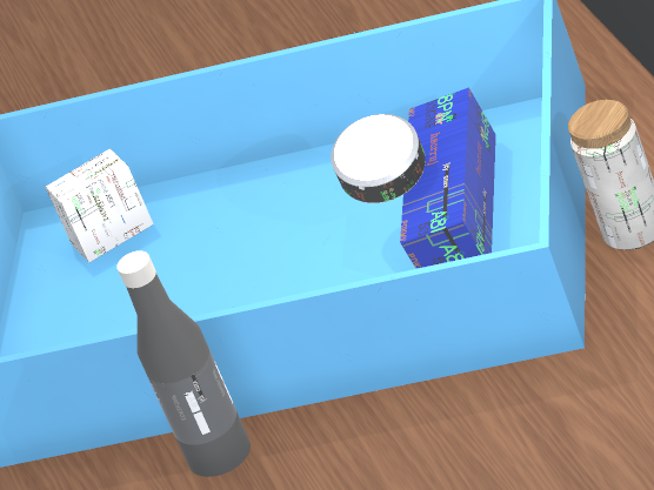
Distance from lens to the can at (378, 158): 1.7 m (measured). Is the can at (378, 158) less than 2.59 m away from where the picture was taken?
yes
